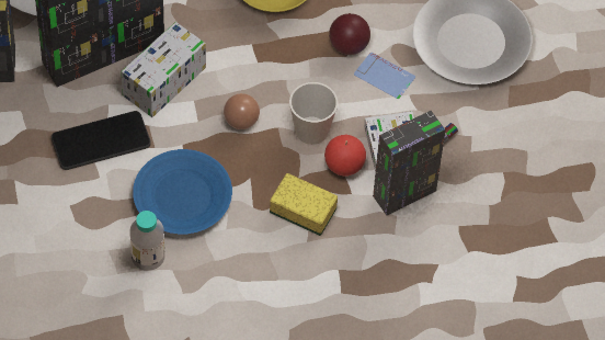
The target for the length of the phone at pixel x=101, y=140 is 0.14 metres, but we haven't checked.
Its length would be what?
0.15 metres.
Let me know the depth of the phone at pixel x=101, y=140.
3.56 metres.
